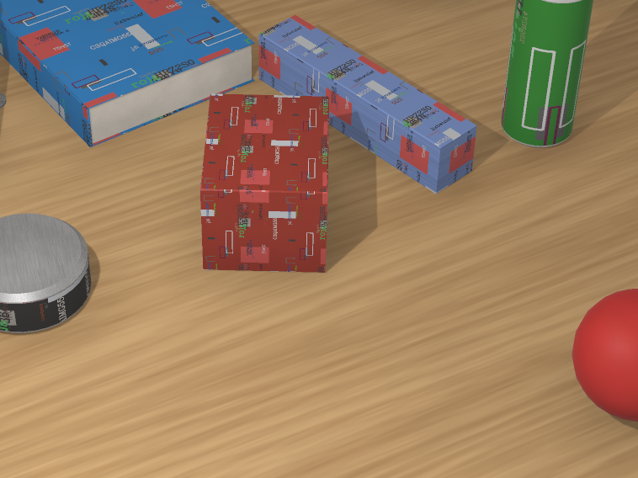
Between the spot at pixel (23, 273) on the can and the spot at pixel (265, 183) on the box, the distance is 0.165 m.
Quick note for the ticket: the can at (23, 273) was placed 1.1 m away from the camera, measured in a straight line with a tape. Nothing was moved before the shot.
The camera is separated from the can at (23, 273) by 1.1 m.
